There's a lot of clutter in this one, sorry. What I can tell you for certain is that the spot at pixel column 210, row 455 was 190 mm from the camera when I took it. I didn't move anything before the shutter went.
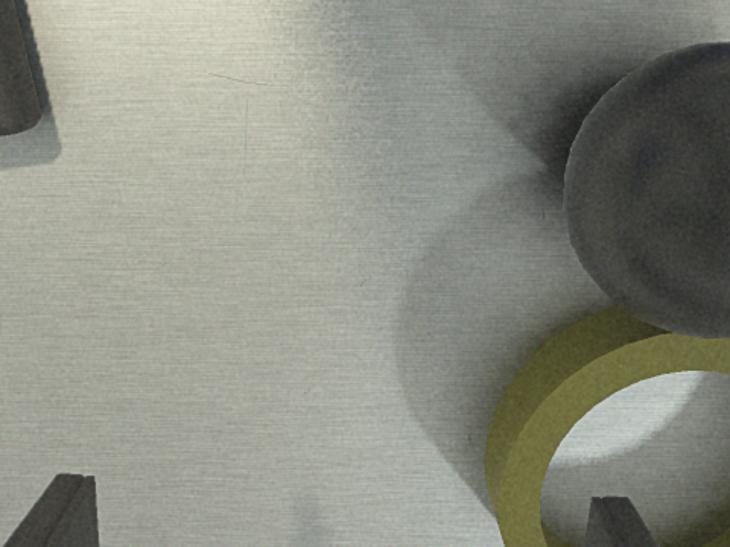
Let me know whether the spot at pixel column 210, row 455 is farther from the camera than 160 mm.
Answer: yes
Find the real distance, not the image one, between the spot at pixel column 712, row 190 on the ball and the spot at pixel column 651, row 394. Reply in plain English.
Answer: The direct distance between the spot at pixel column 712, row 190 on the ball and the spot at pixel column 651, row 394 works out to 75 mm.
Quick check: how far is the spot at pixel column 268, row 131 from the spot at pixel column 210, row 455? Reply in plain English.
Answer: As the crow flies, the spot at pixel column 268, row 131 to the spot at pixel column 210, row 455 is 73 mm.
